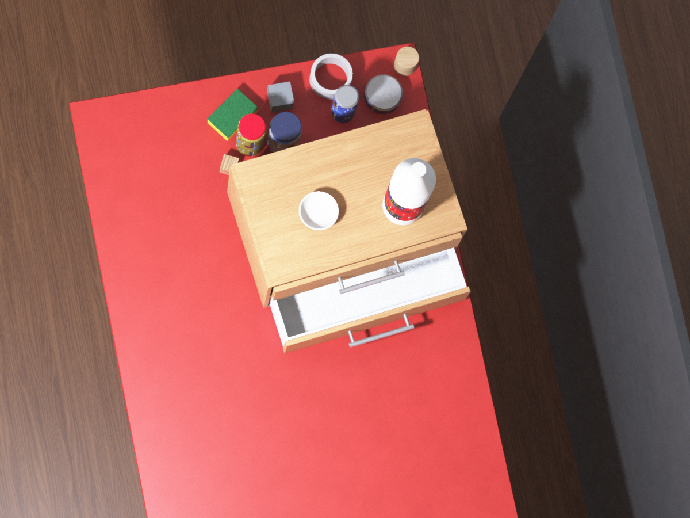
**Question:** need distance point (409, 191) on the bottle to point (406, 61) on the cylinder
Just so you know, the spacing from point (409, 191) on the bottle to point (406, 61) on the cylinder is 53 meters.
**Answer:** That 53 meters doesn't fit this picture. I'd estimate 0.58 meters.

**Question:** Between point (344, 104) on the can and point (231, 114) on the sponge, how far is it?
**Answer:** 0.27 meters

